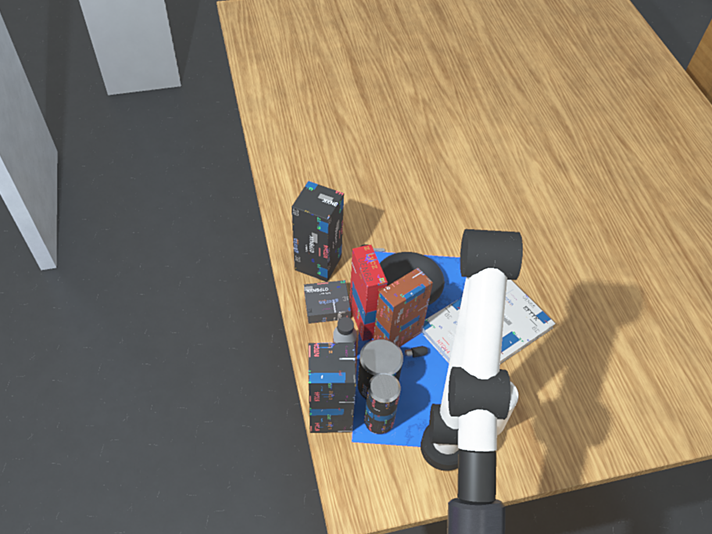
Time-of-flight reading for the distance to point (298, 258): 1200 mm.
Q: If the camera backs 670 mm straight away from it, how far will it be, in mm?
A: 1870
